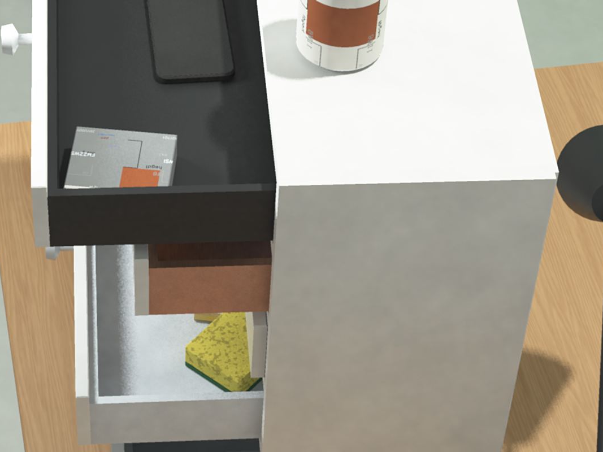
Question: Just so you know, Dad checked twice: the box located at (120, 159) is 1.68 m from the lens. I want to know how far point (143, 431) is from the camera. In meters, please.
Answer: Approx. 1.84 m

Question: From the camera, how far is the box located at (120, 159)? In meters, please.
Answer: 1.68 m

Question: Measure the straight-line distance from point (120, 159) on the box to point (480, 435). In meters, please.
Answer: Approx. 0.43 m

